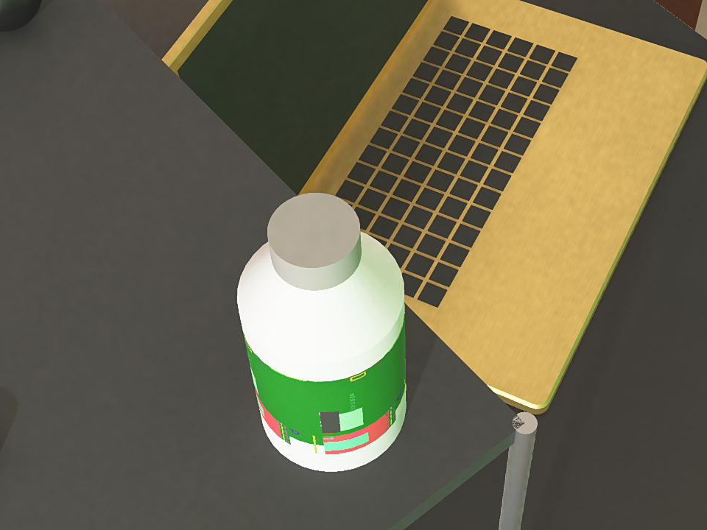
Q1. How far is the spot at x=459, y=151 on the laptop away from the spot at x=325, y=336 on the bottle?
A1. 0.576 m.

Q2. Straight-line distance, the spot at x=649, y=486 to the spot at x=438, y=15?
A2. 0.437 m.

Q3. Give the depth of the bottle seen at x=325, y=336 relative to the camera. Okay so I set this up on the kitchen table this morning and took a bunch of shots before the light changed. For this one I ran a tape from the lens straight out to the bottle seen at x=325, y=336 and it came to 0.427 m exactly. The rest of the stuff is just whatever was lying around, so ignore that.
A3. 0.427 m.

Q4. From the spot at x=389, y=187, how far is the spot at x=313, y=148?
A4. 0.065 m.

